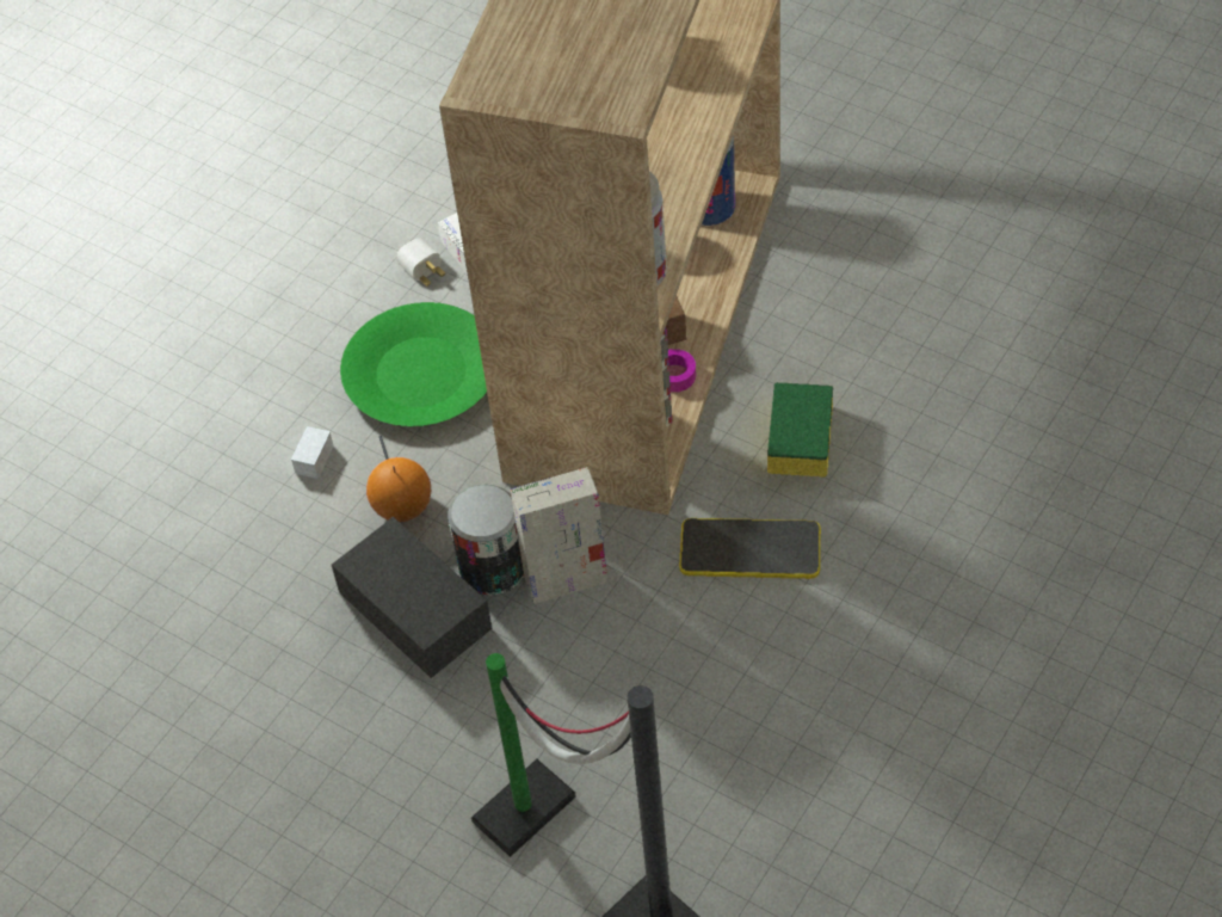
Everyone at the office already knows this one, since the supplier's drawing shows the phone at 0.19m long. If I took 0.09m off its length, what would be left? It works out to 0.1m.
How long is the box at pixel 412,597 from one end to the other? The span of the box at pixel 412,597 along its longest direction is 0.21m.
